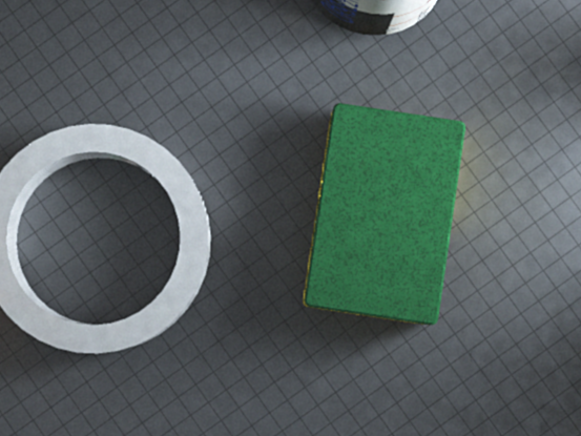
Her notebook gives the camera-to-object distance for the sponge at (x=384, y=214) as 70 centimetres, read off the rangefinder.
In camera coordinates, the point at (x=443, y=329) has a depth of 73.2 centimetres.
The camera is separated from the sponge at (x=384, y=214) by 70 centimetres.
